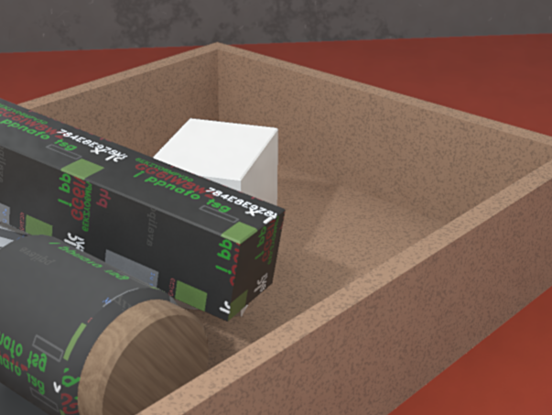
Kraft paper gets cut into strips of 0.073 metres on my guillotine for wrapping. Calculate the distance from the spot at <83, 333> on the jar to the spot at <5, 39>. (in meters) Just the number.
0.616
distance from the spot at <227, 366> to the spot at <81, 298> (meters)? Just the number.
0.079
